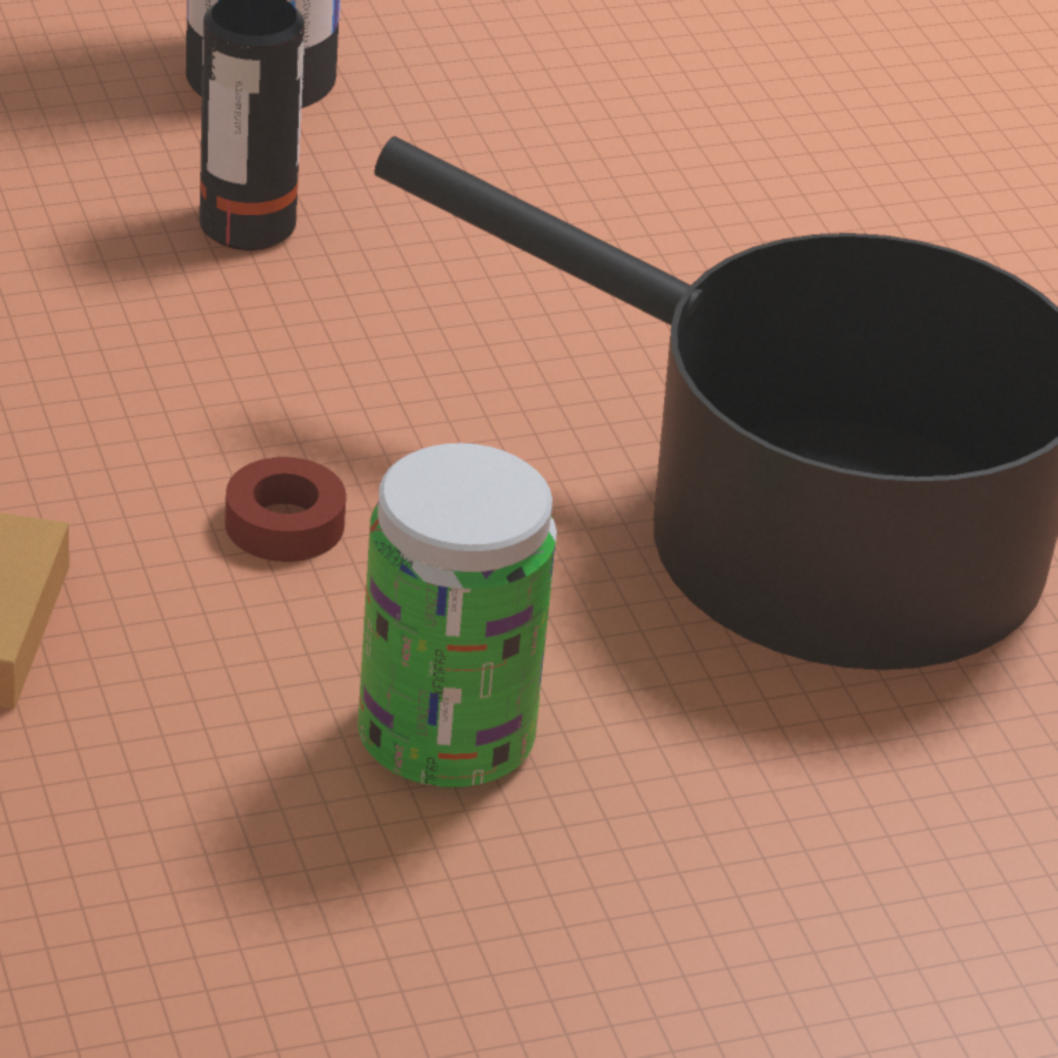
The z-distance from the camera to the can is 185 centimetres.
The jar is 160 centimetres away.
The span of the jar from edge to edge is 8 centimetres.
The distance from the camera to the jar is 160 centimetres.
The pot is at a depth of 190 centimetres.
